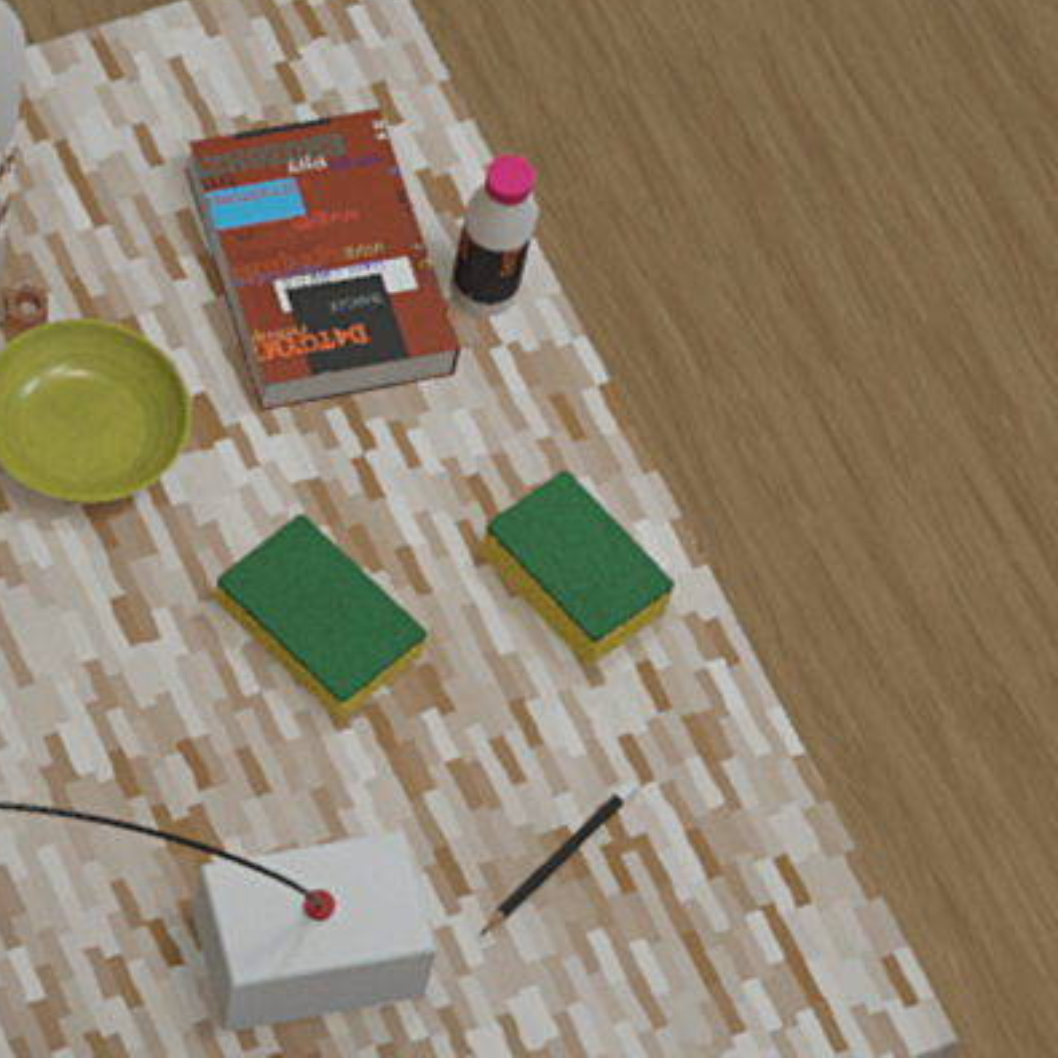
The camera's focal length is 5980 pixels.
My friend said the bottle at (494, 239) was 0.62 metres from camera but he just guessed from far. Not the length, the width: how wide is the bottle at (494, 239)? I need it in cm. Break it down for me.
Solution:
Distance from the camera ≈ 377.7 cm
Endpoints: (461, 227), (529, 244)
Apparent size = sqrt((529 - 461)^2 + (244 - 227)^2) = 70 px
Real size = distance from the camera * apparent size / focal length = 377.7 * 70 / 5980 = 4.4 cm
